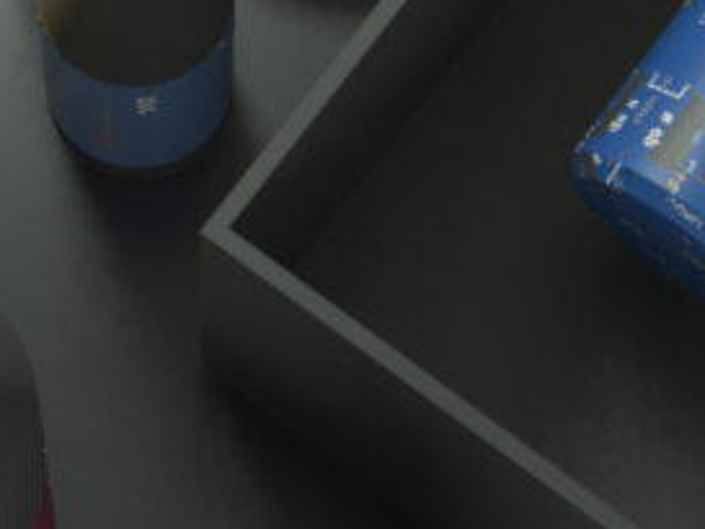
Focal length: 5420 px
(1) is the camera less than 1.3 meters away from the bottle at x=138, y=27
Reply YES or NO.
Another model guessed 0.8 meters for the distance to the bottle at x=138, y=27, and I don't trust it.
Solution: NO
